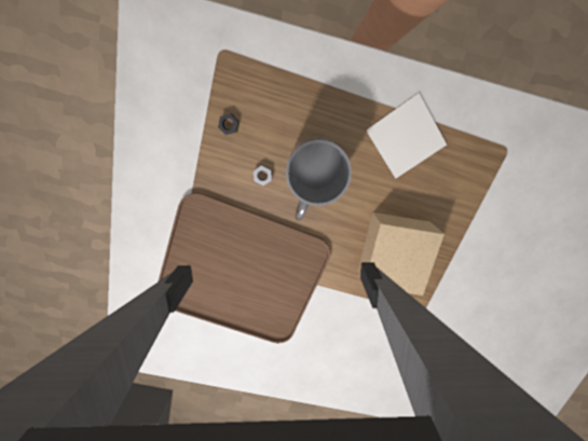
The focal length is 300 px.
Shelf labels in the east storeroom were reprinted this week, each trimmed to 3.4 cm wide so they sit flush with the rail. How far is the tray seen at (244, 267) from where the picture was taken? 51.6 cm.
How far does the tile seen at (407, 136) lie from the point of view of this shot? 43.8 cm.
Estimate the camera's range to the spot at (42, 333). 133.4 cm.
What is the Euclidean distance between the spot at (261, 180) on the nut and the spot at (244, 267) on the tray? 15.5 cm.
